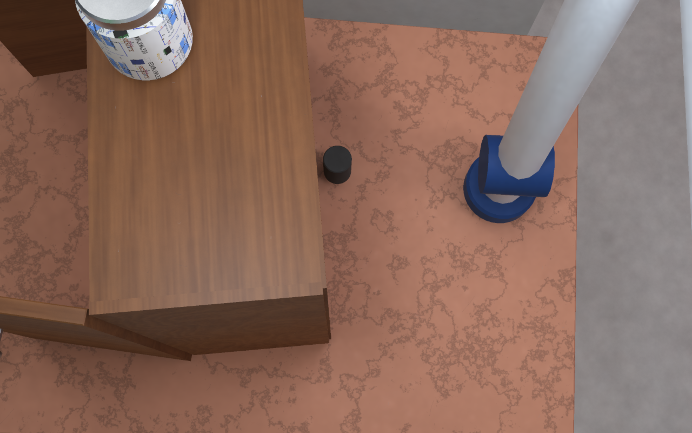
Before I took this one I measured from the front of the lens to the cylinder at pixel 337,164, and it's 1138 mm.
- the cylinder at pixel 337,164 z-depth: 1138 mm.
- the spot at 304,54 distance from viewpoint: 709 mm.
